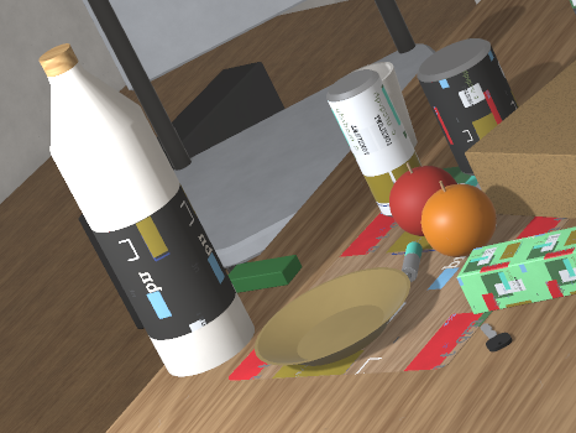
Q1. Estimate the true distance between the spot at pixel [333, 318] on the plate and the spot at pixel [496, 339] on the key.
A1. 0.21 m

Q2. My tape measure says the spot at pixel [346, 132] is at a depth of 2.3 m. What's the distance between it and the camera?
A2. 2.3 m

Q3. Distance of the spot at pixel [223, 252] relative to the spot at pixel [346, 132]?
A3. 1.09 m

